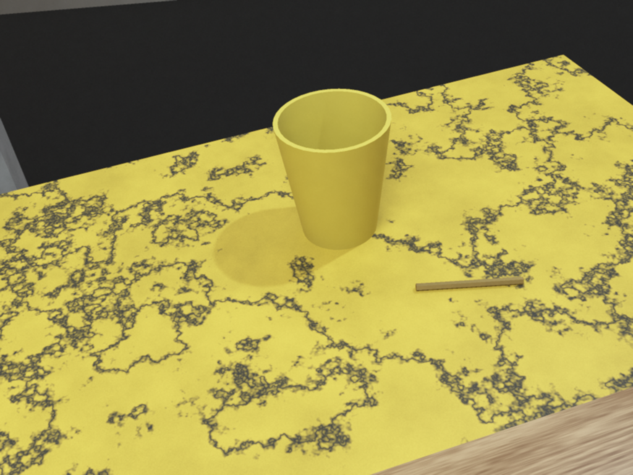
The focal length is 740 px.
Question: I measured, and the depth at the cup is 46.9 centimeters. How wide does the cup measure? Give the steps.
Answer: Depth = 46.9 cm (as stated)
Edge pixels: (283, 161), (383, 175)
Size in the image = sqrt((383 - 283)^2 + (175 - 161)^2) = 101 px
Actual size = depth * size in the image / focal length = 46.9 * 101 / 740 = 6.4 cm
